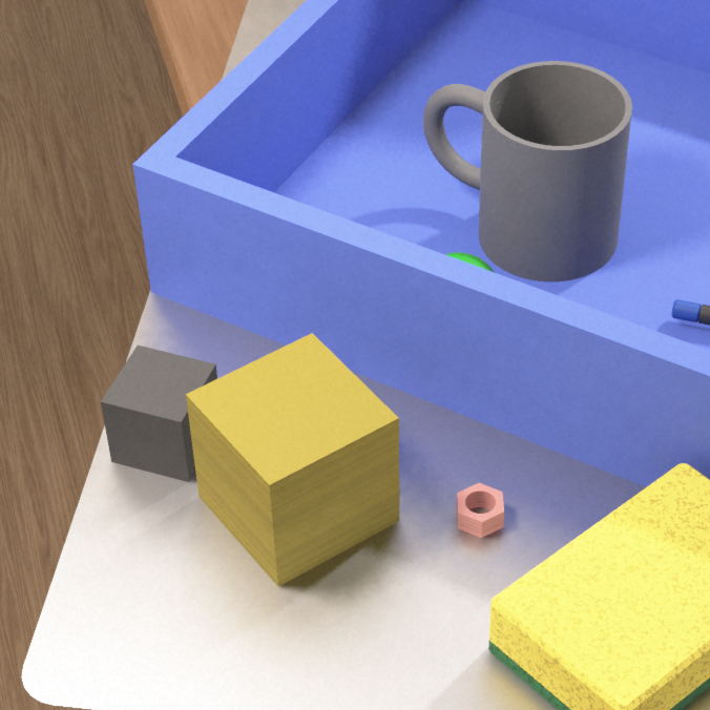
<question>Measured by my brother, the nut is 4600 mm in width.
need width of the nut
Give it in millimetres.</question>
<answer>About 19 mm, going by the photo. Is 4600 mm a typo?</answer>
